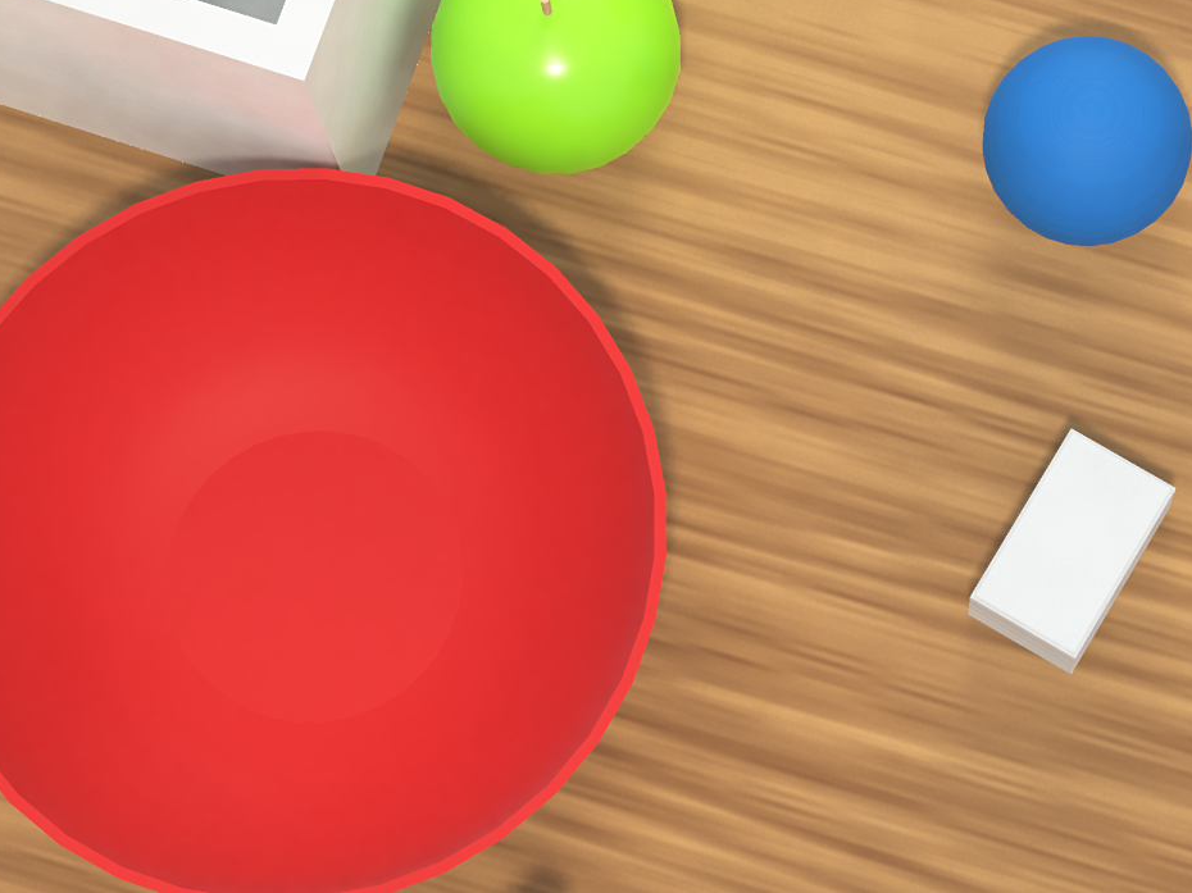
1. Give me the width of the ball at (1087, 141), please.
5.6 cm.
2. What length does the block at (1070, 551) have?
5.7 cm.
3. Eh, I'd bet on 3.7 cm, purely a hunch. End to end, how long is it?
5.7 cm.
